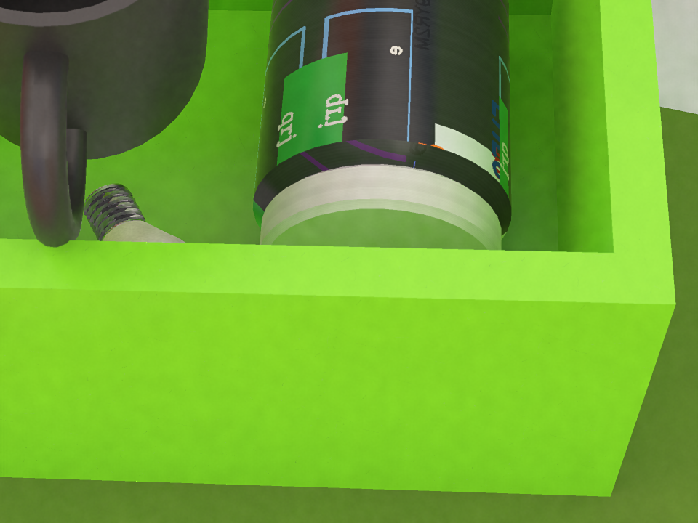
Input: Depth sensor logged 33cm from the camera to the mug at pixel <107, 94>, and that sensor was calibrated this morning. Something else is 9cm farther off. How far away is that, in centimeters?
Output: 42cm
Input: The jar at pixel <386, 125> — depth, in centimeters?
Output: 38.1cm
